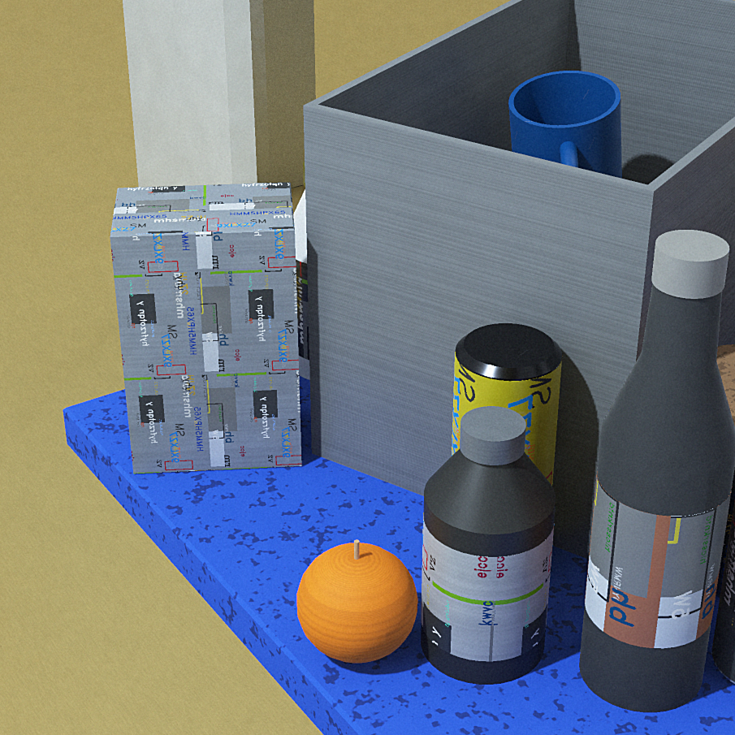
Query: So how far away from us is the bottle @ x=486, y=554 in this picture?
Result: 68.7 cm
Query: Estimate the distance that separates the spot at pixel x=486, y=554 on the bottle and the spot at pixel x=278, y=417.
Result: 21.9 cm
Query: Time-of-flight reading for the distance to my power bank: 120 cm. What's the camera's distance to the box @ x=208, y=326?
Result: 83.5 cm
